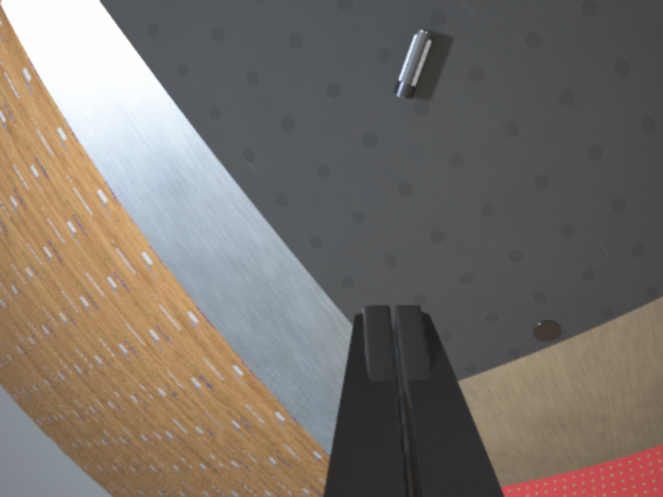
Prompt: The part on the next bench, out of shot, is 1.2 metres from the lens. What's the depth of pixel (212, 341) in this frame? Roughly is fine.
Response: Seen from the camera, pixel (212, 341) lies at a depth of 1.93 metres.

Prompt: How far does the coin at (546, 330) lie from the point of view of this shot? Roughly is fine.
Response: The depth of the coin at (546, 330) is 0.38 metres.

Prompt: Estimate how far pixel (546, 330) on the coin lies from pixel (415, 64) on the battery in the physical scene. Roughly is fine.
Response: From pixel (415, 64) on the battery to pixel (546, 330) on the coin it is 0.26 metres.

